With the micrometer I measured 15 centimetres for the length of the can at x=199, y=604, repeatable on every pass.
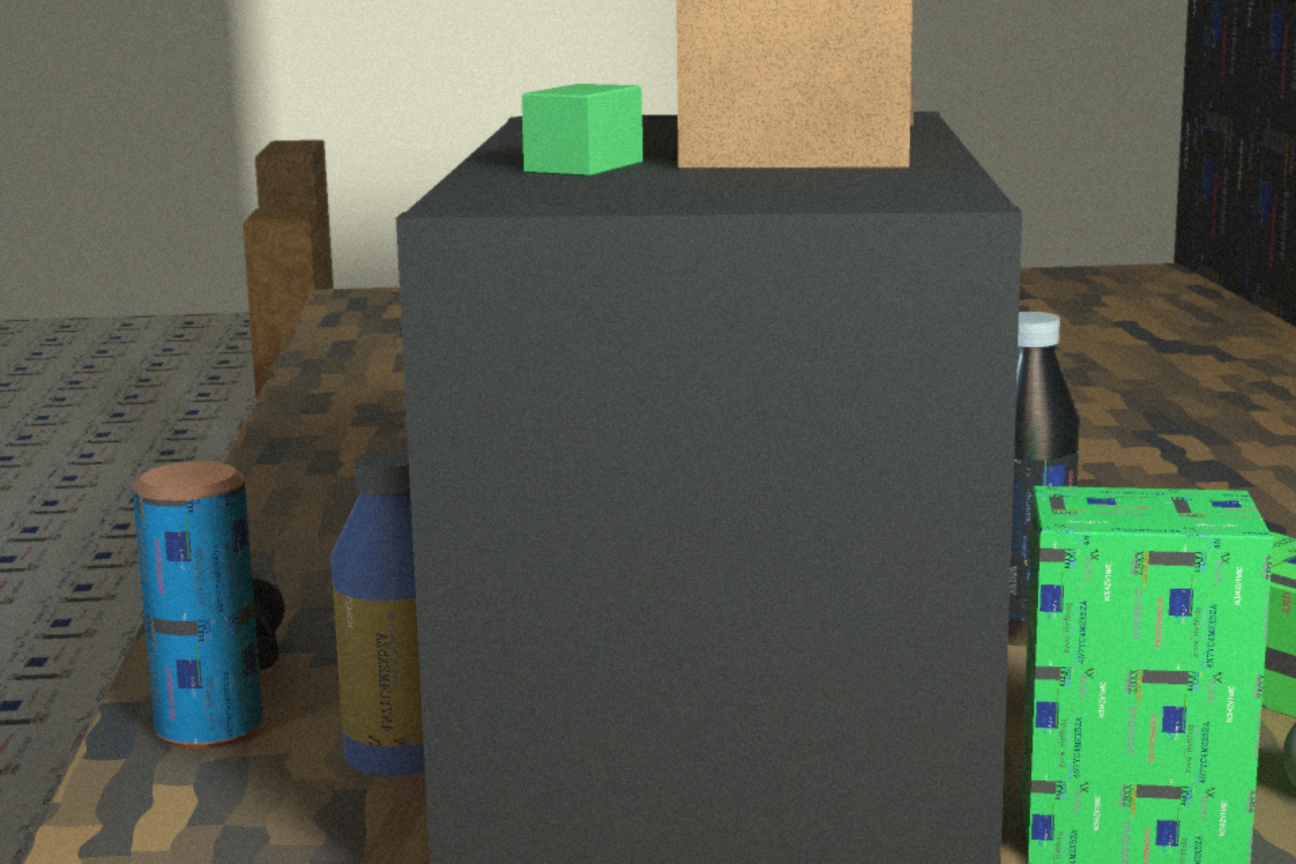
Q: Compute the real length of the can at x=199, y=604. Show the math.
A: Physical span = 15.0 cm, as given
No estimate is needed, so the answer is 15.0 cm.
